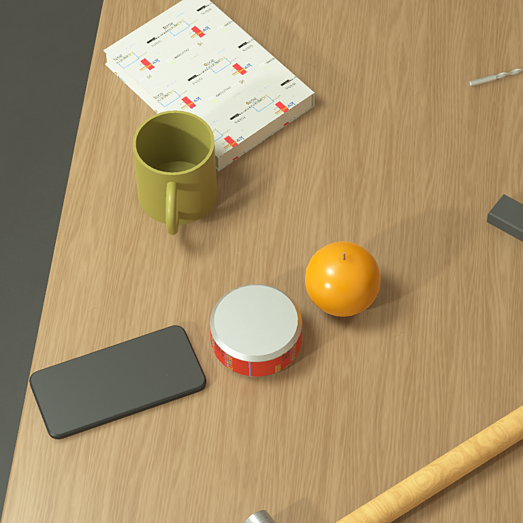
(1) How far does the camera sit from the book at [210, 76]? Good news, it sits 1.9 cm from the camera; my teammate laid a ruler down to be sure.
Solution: 1.9 cm can't be right. It looks like about 1.9 m.
